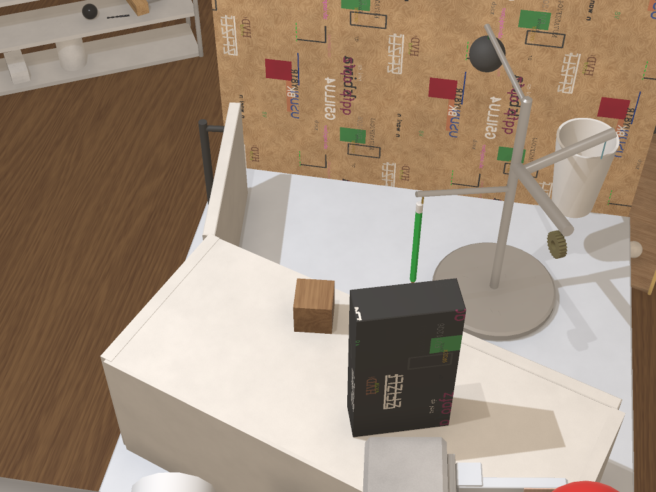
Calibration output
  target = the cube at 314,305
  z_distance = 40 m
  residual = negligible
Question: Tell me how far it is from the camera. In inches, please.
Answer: Roughly 40.1 in. The 40 m figure must have the wrong number or unit.

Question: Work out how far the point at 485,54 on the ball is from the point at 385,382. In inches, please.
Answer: 16.2 in

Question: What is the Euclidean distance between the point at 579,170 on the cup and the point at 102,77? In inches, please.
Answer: 79.6 in

